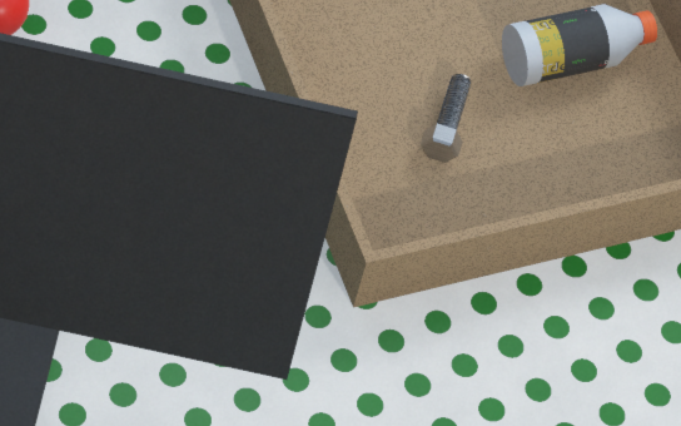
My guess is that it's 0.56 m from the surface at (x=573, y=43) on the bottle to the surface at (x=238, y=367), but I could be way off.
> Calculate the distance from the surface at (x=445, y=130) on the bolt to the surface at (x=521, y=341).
about 0.21 m
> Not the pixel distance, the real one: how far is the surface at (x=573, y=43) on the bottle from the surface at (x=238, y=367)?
about 0.5 m
